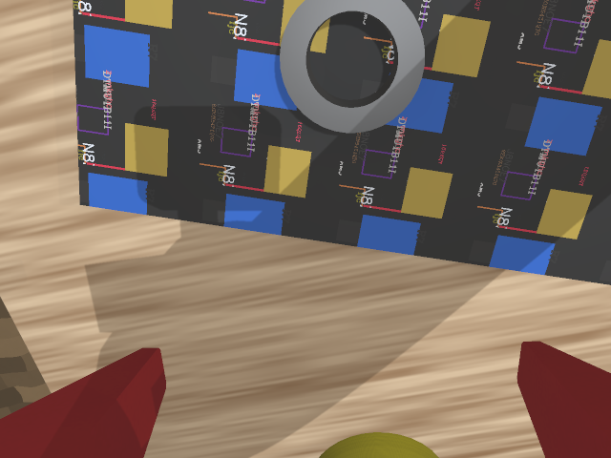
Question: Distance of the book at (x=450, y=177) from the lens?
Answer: 21 cm

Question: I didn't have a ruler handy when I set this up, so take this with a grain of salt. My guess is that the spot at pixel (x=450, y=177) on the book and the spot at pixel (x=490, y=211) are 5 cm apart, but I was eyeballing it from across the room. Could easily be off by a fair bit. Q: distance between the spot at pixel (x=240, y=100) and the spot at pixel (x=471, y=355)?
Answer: 16 cm

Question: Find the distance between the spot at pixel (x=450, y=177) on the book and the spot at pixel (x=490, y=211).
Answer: 2 cm

